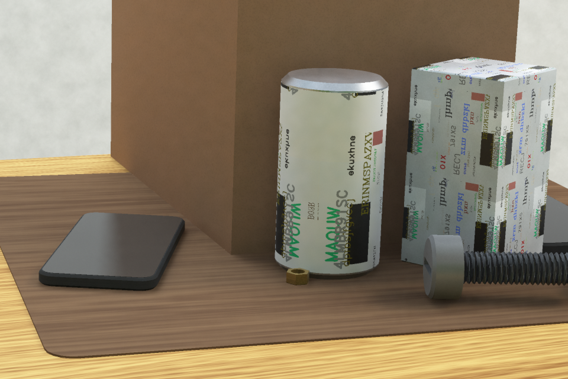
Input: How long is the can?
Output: 0.132m
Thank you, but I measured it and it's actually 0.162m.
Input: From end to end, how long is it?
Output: 0.162m
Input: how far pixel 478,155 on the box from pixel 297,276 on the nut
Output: 0.164m
